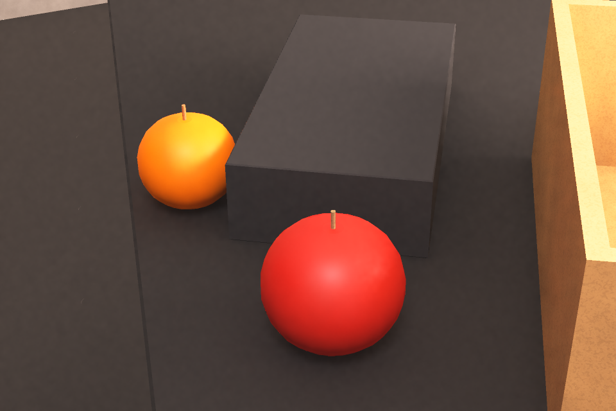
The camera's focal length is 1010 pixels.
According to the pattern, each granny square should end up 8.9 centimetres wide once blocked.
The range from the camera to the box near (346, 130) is 64.6 centimetres.
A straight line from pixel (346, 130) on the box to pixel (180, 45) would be 30.8 centimetres long.
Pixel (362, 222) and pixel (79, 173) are 188.7 centimetres apart.
